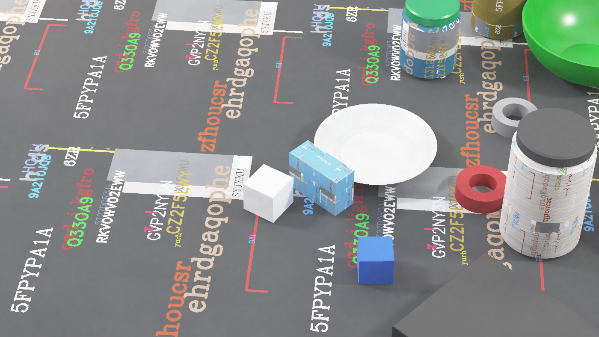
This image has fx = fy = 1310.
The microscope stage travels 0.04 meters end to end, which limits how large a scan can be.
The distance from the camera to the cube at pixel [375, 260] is 1.38 meters.
